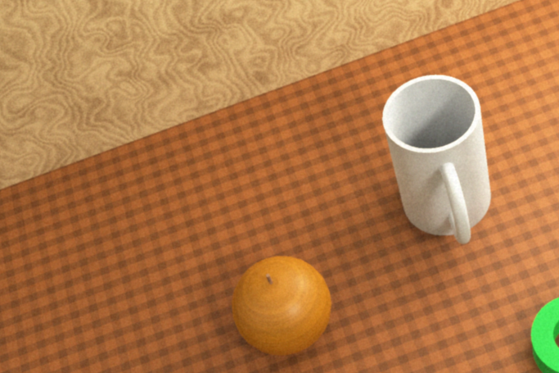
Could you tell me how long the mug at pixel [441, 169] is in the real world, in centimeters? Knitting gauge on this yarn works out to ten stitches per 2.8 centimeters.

11.9

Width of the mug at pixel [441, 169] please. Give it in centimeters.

6.4

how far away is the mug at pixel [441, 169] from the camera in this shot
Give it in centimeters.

75.1

